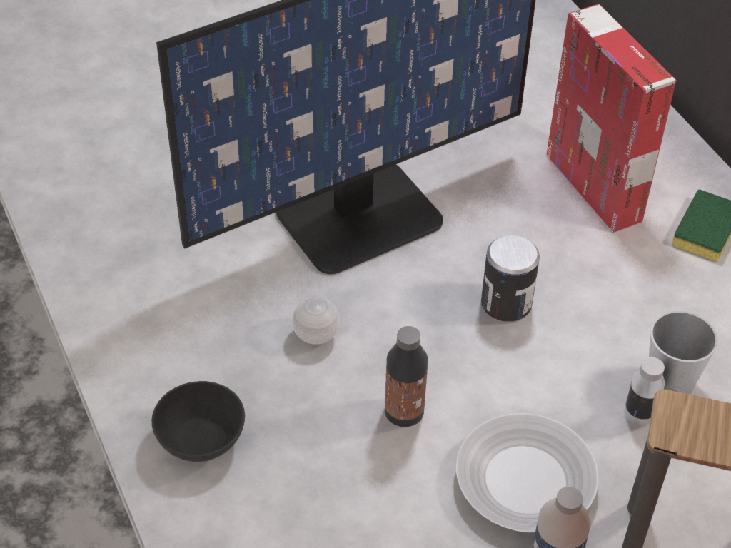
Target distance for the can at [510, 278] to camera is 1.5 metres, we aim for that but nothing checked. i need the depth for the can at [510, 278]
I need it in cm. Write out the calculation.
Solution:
Physical span: about 7.2 cm
Edges: (484, 274), (535, 282)
Span in the image = sqrt((535 - 484)^2 + (282 - 274)^2) = 52 px
Focal length: about 1330 px
Distance = focal length * physical span / span in the image = 1330 * 7.2 / 52 = 184.2 cm
